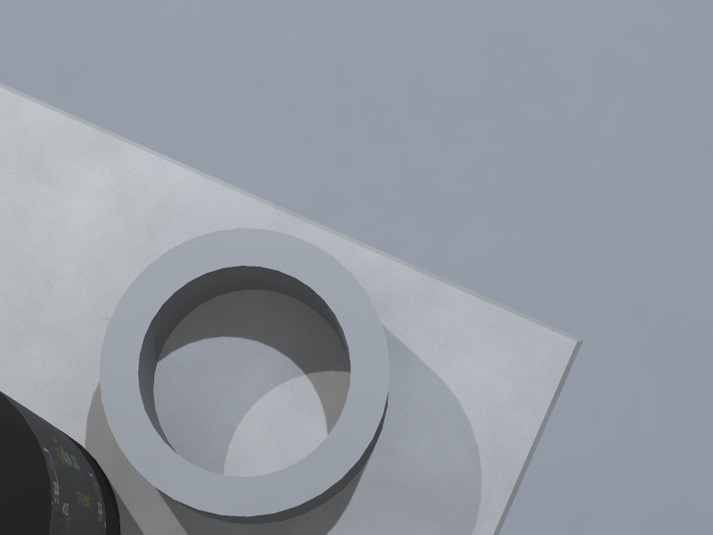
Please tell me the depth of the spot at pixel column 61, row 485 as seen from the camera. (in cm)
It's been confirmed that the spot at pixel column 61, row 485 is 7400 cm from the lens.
That 7400 cm doesn't fit this picture. I'd estimate 58.1 cm.

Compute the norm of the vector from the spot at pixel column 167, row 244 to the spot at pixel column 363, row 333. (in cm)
It comes to 10 cm.

